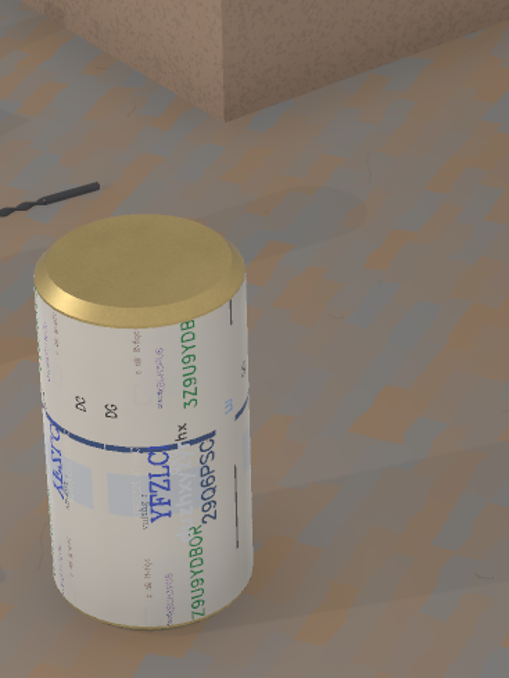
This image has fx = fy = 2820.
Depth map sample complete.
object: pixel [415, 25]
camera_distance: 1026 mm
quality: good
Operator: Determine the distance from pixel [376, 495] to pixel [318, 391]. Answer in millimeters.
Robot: around 56 mm
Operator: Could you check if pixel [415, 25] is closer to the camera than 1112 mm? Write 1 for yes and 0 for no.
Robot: 1
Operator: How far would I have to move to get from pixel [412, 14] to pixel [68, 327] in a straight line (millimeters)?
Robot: around 361 mm
